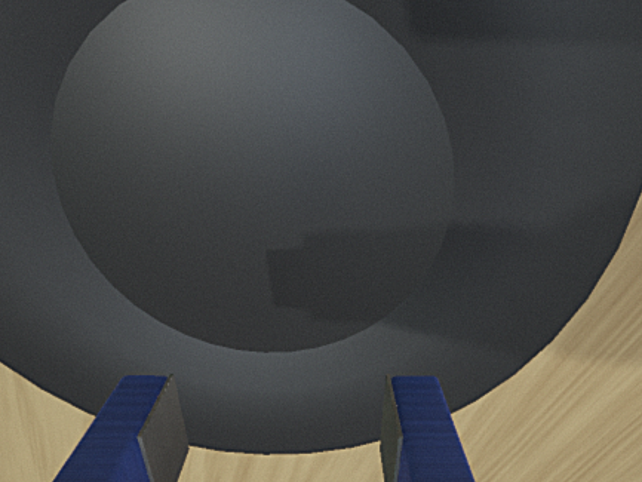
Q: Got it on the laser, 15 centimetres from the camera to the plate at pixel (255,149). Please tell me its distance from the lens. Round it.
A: It's 15 centimetres away.
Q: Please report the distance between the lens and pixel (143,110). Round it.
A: 14 centimetres from the camera.
